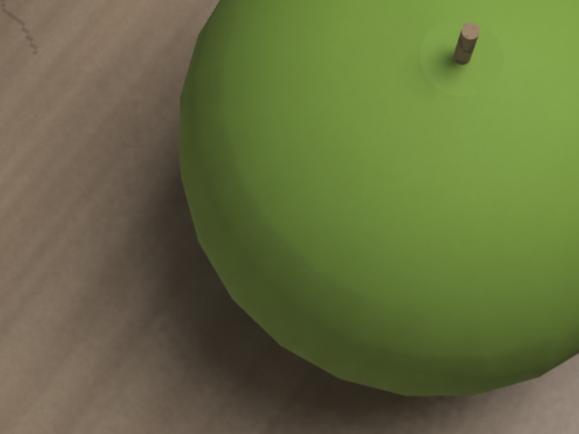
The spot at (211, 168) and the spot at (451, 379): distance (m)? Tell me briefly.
The straight-line distance between the spot at (211, 168) and the spot at (451, 379) is 0.05 meters.

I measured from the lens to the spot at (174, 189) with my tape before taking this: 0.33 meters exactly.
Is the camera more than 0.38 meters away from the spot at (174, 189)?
No.

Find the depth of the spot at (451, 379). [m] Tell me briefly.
The range from the camera to the spot at (451, 379) is 0.28 meters.

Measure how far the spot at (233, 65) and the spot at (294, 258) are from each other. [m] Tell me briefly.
The 3D distance between the spot at (233, 65) and the spot at (294, 258) comes to 0.03 meters.

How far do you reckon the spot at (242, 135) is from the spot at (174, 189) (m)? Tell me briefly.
The distance from the spot at (242, 135) to the spot at (174, 189) is 0.07 meters.

